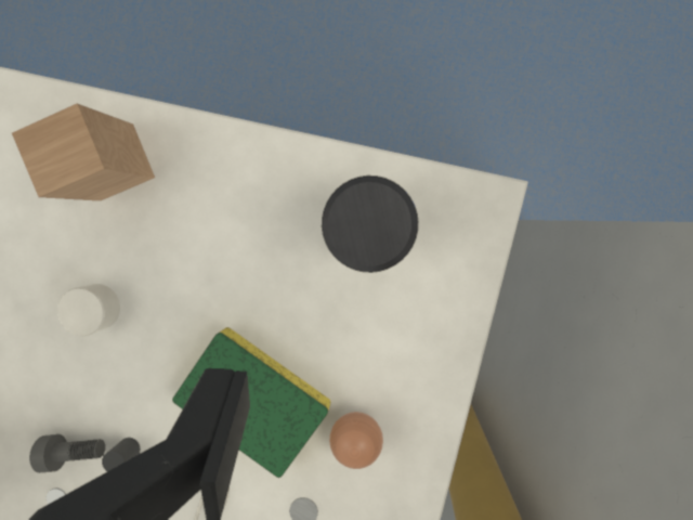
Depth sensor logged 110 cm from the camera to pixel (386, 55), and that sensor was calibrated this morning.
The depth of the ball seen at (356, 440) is 35.7 cm.
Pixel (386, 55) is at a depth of 110 cm.
